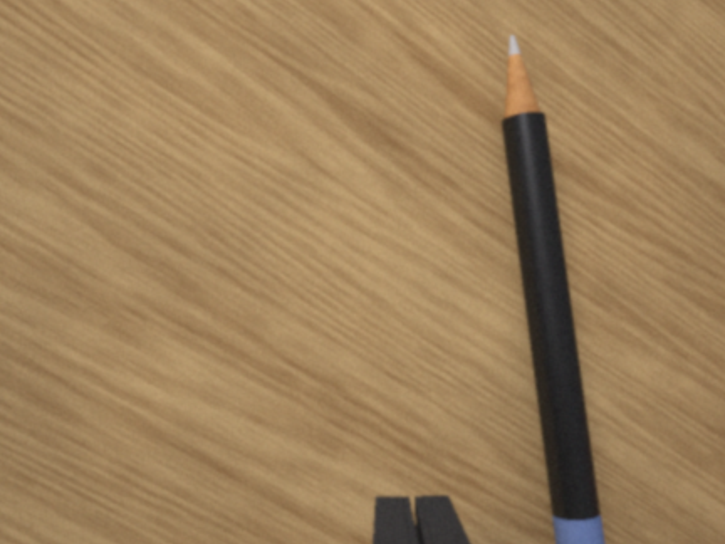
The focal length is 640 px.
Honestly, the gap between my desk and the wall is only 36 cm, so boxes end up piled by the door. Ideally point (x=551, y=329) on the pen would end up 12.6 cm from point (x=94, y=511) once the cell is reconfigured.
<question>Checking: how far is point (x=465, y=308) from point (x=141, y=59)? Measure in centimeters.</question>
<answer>9.3 cm</answer>
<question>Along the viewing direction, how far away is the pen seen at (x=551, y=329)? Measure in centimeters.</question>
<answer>14.9 cm</answer>
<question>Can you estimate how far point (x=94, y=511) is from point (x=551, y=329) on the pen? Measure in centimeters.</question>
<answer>10.3 cm</answer>
